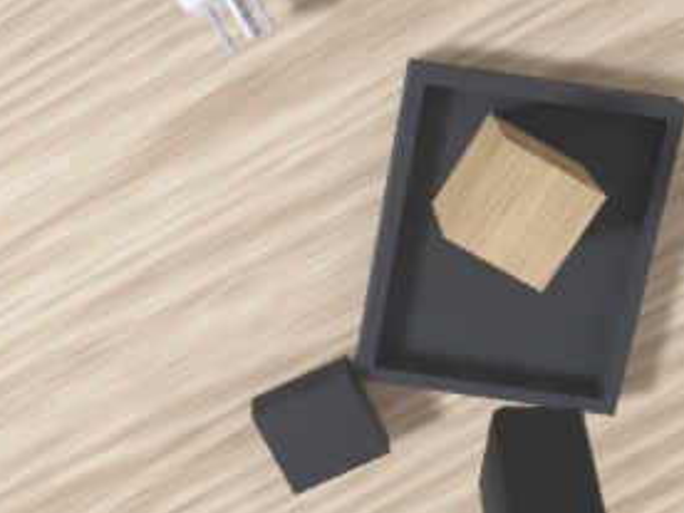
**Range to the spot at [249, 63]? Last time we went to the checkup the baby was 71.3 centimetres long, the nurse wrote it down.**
approximately 40.4 centimetres

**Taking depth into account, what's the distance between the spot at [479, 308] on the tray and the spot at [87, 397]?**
approximately 12.7 centimetres

